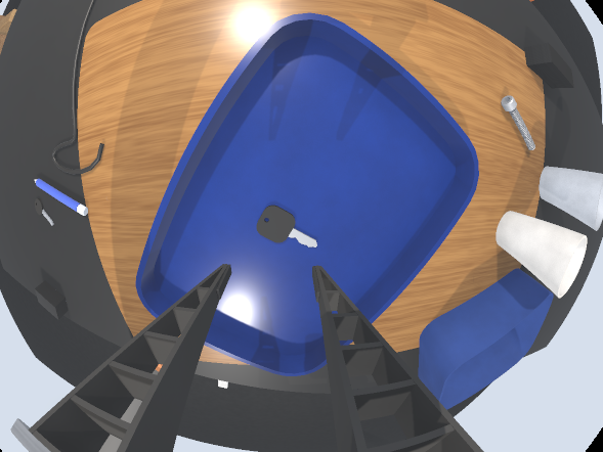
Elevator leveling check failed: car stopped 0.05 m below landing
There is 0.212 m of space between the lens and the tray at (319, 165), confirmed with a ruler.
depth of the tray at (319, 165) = 0.212 m.
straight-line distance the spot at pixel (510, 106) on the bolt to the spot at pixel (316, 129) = 0.268 m.
